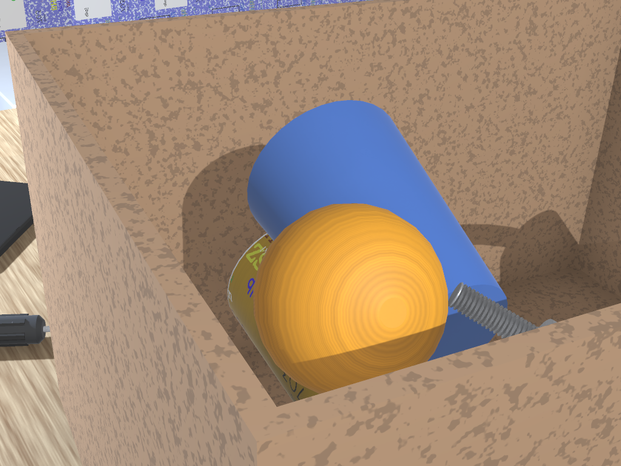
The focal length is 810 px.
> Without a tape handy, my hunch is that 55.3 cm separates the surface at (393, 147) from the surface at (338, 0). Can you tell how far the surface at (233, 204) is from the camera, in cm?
46.9
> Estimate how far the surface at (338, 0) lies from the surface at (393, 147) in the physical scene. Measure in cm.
375.8
